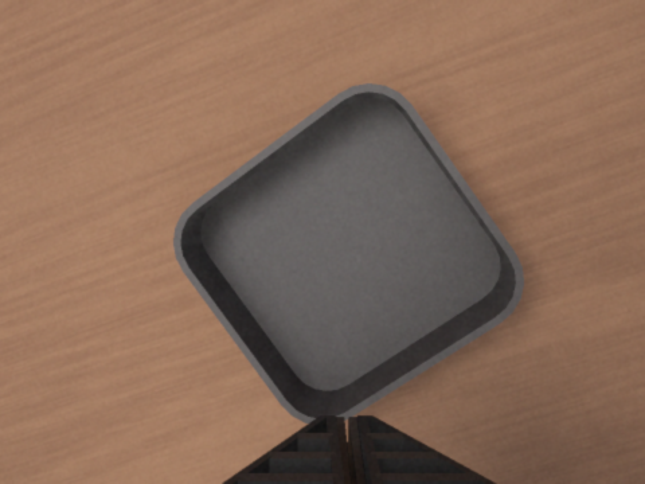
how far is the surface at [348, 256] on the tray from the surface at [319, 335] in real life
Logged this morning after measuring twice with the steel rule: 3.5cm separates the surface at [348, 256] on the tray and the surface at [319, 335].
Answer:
3.5cm
